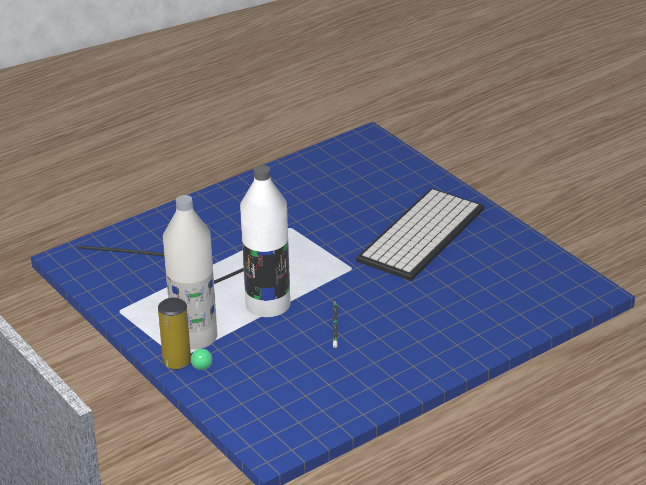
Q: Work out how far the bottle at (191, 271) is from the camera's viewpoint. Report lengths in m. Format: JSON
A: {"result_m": 3.15}
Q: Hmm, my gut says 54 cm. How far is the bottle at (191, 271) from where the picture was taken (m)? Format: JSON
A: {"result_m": 3.15}
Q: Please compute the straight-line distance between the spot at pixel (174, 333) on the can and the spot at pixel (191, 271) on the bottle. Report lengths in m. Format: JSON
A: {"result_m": 0.12}
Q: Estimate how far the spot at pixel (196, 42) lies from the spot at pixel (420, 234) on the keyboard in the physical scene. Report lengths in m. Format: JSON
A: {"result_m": 2.36}
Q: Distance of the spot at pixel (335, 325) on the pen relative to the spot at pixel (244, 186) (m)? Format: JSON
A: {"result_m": 0.54}
